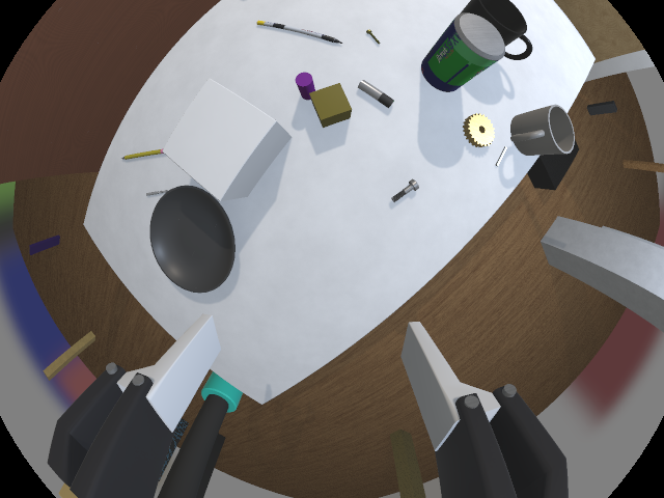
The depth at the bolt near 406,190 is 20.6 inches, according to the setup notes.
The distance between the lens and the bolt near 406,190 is 20.6 inches.
